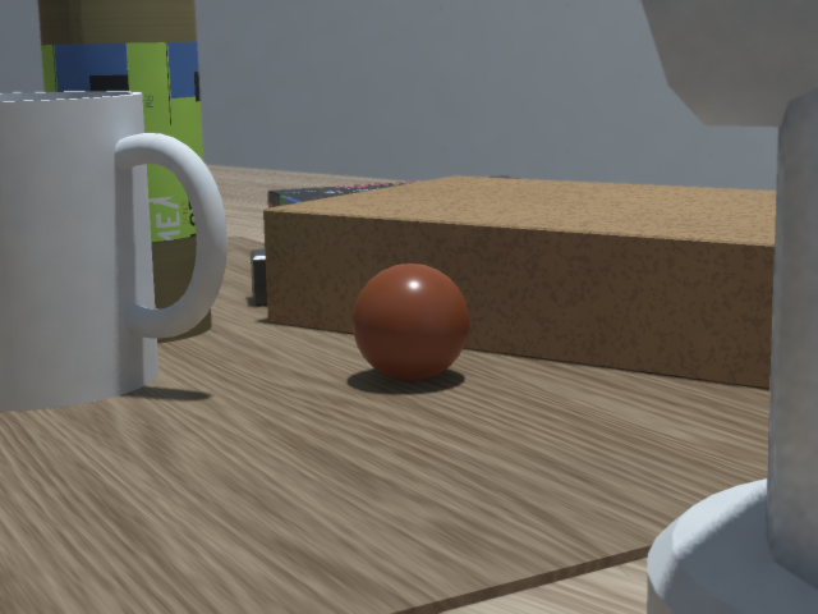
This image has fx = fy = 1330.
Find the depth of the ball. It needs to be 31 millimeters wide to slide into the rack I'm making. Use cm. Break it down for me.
Real size ≈ 3.8 cm
Edges: (353, 322), (468, 322)
Size in the image = 468 - 353 = 115 px
Depth = focal length × real size / size in the image = 1330 × 3.8 / 115 = 43.9 cm
